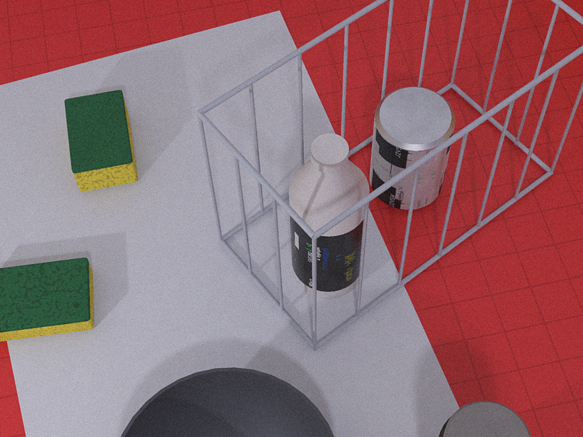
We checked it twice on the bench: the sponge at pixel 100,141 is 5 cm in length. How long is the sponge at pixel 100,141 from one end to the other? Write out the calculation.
Real size = 5.0 cm (as stated)
No estimate is needed, so the answer is 5.0 cm.
